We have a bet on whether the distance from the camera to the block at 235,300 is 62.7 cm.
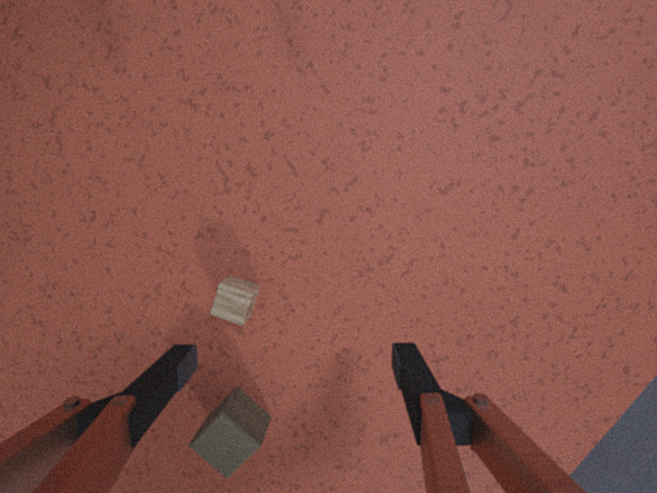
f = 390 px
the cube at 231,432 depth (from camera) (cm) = 22.8
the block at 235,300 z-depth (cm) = 22.7
